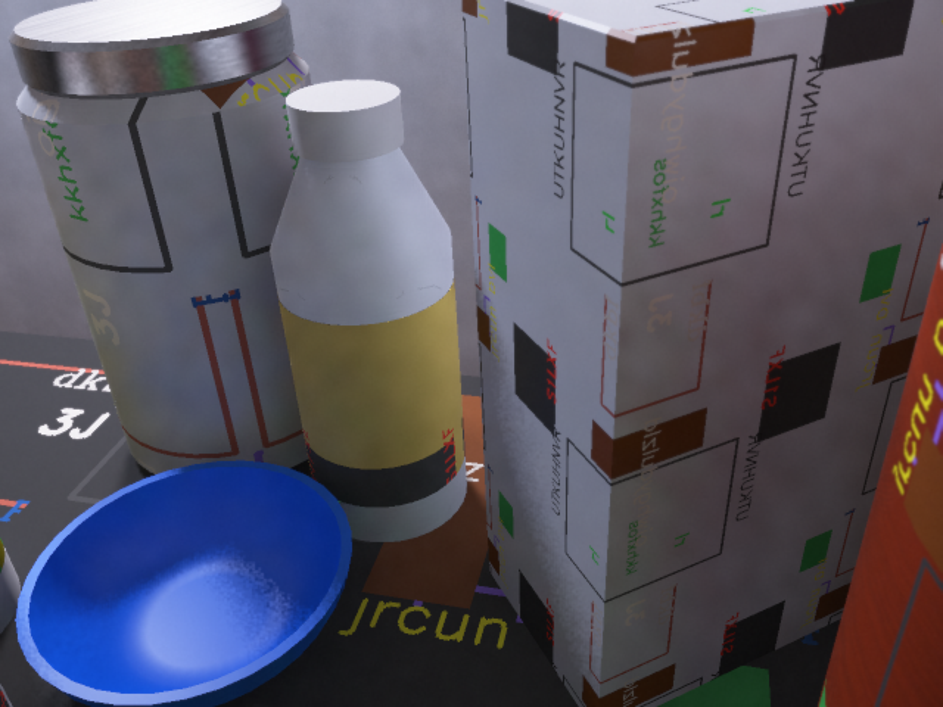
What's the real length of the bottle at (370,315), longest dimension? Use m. 0.141
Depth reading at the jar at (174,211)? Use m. 0.243
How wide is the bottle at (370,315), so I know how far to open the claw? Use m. 0.05
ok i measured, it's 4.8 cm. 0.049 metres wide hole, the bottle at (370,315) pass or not yes
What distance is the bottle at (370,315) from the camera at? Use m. 0.224
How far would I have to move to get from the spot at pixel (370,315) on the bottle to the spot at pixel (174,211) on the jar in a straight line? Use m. 0.063
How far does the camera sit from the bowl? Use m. 0.25
